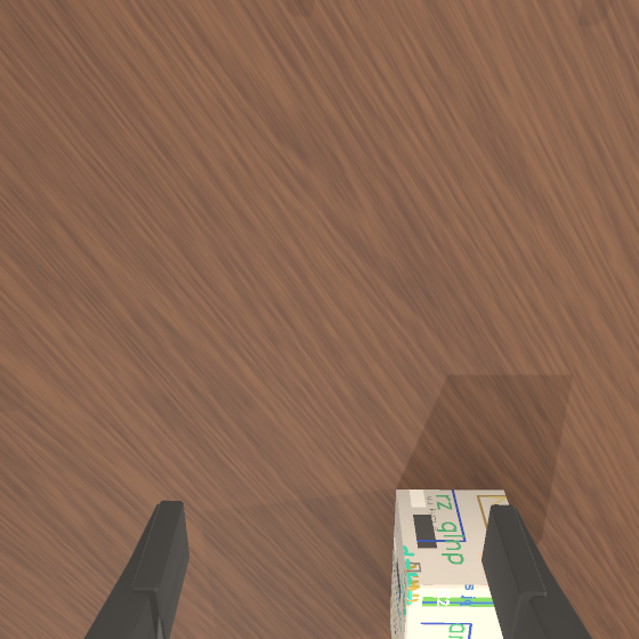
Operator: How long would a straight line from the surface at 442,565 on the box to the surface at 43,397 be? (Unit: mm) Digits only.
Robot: 172
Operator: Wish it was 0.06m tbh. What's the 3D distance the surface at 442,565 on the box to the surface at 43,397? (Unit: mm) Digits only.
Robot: 172
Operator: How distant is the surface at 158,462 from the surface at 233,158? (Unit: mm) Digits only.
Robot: 137
